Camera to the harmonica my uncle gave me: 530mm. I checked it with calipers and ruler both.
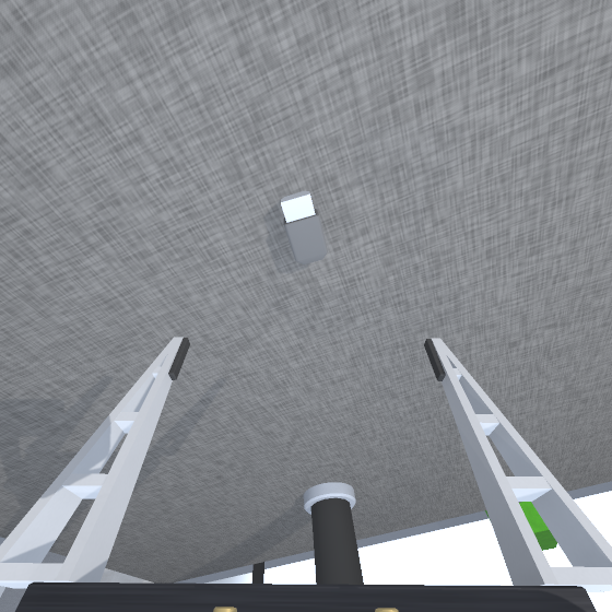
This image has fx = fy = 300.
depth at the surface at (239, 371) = 327mm.
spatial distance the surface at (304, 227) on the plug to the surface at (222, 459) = 371mm.
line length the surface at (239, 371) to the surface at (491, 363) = 291mm.
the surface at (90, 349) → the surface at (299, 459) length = 318mm.
